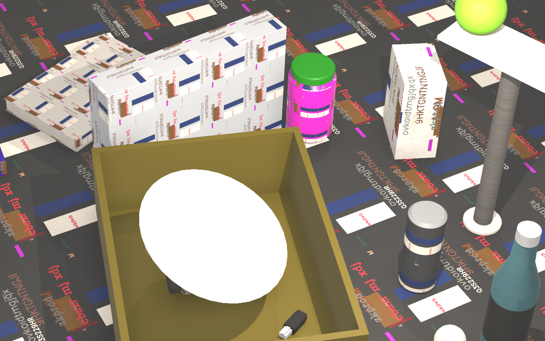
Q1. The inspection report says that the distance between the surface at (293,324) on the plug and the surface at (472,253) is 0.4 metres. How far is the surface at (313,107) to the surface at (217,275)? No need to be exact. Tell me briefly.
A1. 0.5 metres

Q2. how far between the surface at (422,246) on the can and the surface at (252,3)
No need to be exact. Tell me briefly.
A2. I get 1 metre.

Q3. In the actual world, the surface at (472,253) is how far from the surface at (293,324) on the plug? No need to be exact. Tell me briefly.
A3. I get 0.4 metres.

